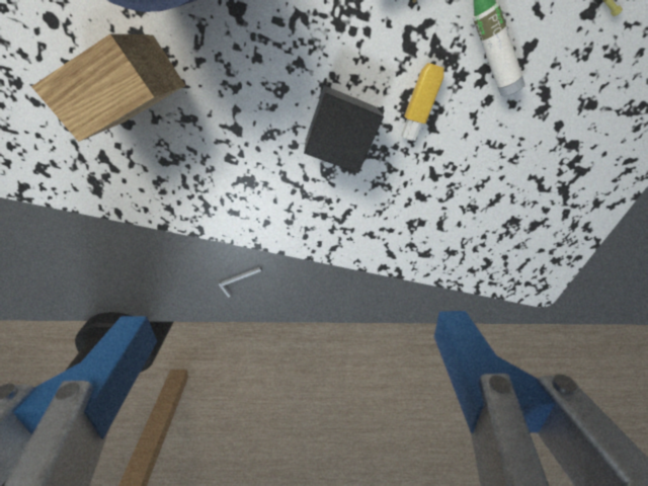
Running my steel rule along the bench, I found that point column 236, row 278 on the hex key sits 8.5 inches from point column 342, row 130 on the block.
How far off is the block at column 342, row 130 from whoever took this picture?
10.2 inches
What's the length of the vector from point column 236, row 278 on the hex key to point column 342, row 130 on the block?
8.5 inches
